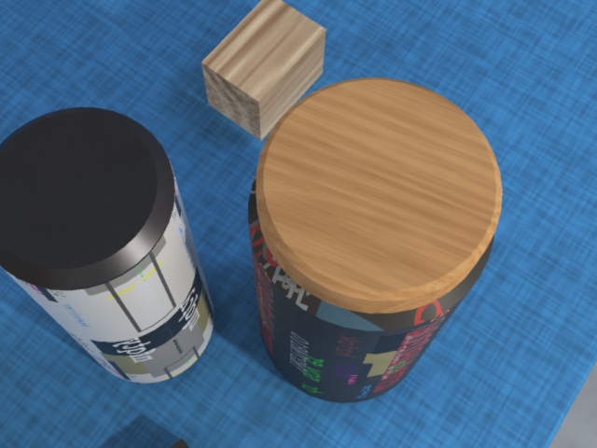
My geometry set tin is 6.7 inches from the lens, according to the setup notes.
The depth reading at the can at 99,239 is 7.8 inches.
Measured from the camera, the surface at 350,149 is 8 inches away.
